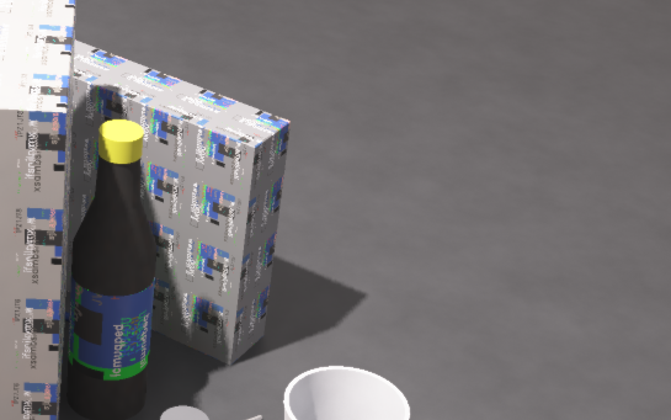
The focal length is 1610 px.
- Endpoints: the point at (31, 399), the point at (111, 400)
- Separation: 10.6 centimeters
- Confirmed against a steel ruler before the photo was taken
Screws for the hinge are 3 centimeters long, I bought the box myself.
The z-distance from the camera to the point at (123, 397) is 117.7 centimeters.
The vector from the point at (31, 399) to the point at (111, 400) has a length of 10.6 centimeters.
